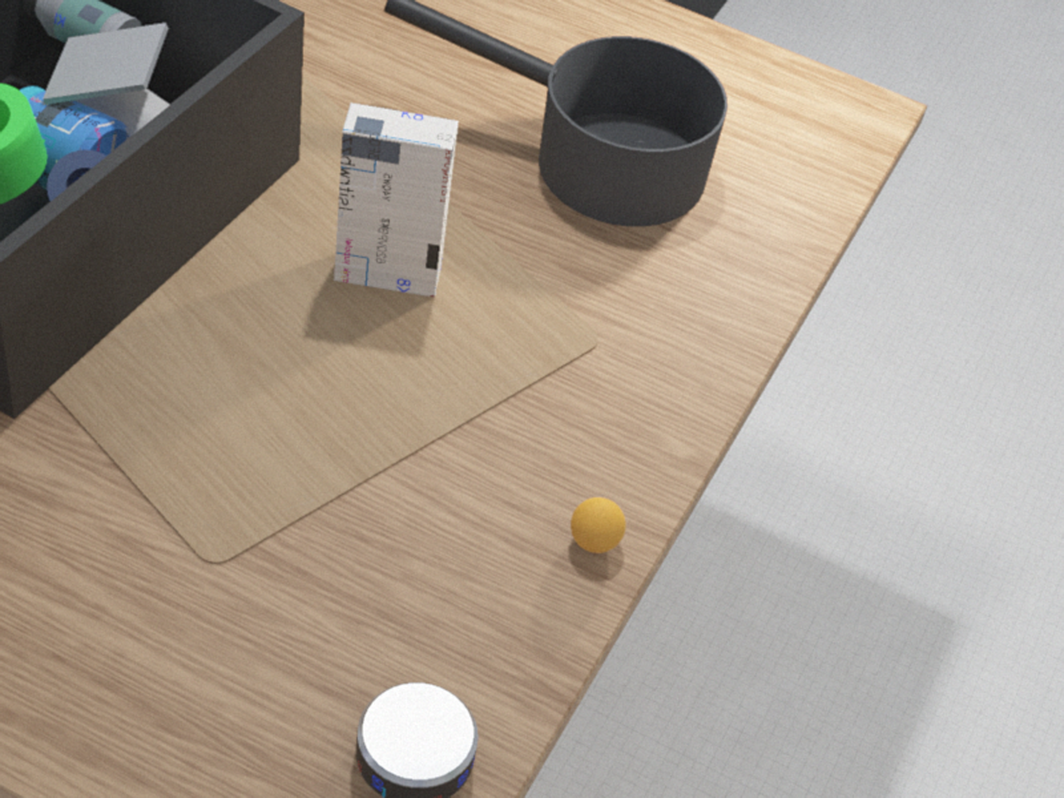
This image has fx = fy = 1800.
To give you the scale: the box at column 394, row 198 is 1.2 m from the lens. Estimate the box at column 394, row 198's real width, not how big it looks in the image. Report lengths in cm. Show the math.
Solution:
Distance from the camera ≈ 120.0 cm (given)
Edge pixels: (339, 193), (447, 206)
Size in pixels = √((447 - 339)² + (206 - 193)²) = 109 px
Actual size = distance from the camera × size in pixels / focal length = 120.0 × 109 / 1800 = 7.3 cm
